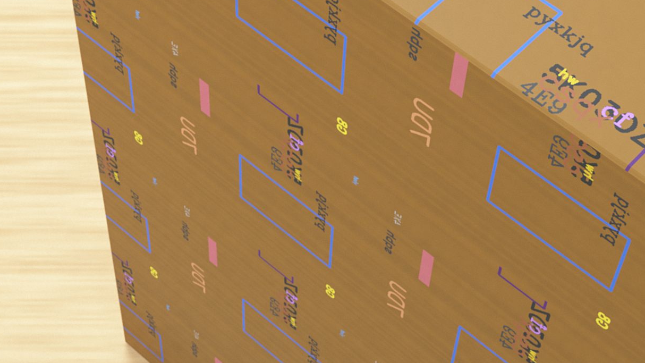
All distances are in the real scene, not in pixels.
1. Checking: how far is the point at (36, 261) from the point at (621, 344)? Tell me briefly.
Roughly 12.8 inches.
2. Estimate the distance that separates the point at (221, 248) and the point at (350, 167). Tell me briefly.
Straight line: 3.9 inches.
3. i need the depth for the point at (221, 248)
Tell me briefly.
About 18 inches.
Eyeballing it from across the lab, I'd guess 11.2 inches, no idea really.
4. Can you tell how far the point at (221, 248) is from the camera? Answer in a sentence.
The point at (221, 248) sits about 18 inches away.
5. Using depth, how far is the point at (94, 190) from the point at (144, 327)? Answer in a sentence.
It comes to 3.5 inches.
